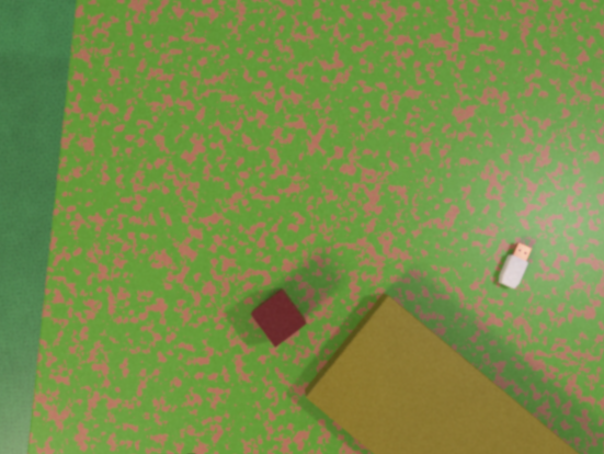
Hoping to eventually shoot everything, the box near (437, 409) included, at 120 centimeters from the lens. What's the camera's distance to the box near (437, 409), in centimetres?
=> The box near (437, 409) sits about 39.8 centimeters away.
